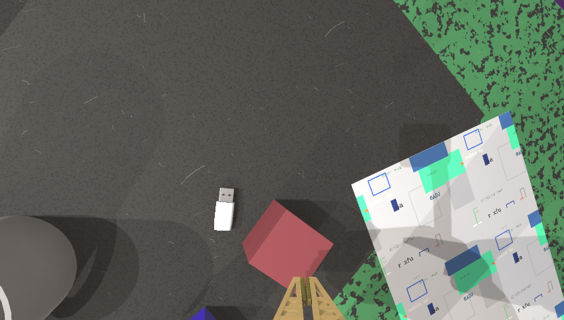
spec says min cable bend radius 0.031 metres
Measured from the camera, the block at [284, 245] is 0.22 metres away.
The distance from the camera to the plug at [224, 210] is 0.25 metres.
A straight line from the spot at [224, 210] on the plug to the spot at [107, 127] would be 0.12 metres long.
